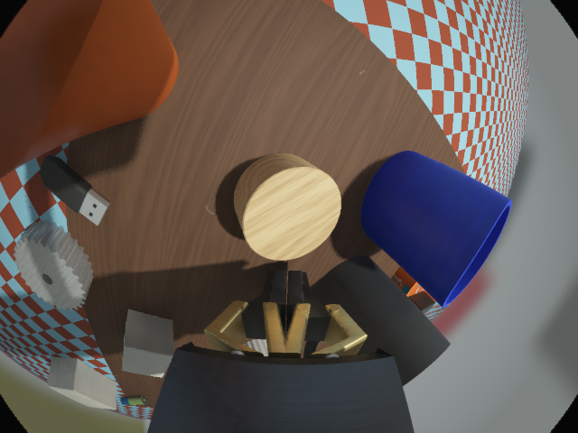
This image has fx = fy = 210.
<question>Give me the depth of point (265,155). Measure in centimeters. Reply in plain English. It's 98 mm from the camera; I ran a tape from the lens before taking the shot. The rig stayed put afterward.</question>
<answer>No need to estimate: it's 9.8cm.</answer>
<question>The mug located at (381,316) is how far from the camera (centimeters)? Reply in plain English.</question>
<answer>The camera is 12cm from the mug located at (381,316).</answer>
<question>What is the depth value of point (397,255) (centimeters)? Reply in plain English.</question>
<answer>11.9cm from the camera.</answer>
